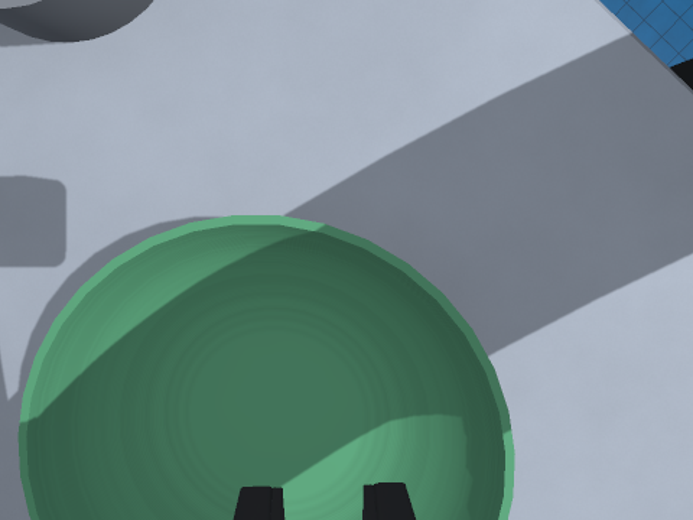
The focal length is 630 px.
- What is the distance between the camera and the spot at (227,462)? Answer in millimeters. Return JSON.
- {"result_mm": 257}
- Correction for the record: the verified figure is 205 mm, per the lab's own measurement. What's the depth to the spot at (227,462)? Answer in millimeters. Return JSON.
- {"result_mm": 205}
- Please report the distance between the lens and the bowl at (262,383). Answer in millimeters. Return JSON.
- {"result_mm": 202}
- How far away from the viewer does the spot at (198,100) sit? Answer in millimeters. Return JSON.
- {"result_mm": 195}
